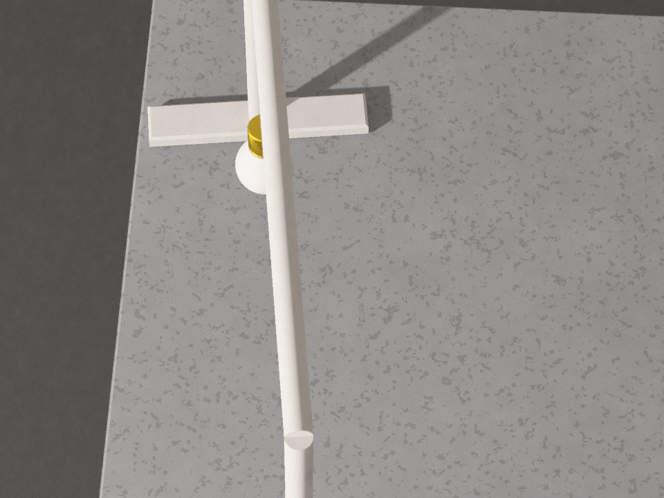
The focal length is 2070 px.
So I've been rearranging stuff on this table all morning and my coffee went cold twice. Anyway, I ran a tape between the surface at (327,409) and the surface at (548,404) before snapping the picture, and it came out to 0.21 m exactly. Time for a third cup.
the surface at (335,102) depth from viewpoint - 2.11 m
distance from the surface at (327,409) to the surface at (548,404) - 0.21 m
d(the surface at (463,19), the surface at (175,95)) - 0.32 m
